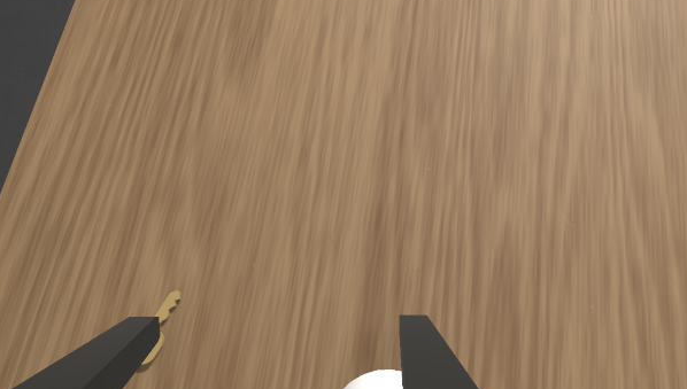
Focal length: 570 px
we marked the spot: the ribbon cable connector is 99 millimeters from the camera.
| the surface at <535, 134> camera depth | 326 millimeters |
